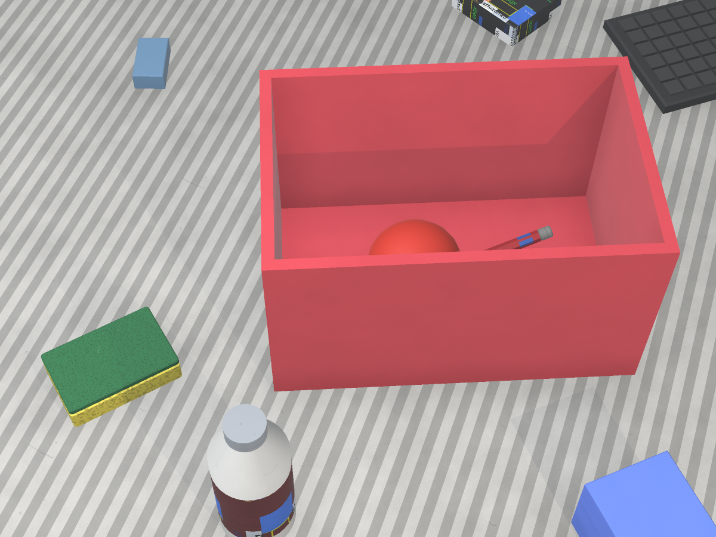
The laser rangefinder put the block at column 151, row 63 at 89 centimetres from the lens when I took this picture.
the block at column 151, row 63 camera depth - 89 centimetres
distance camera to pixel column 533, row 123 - 76.8 centimetres
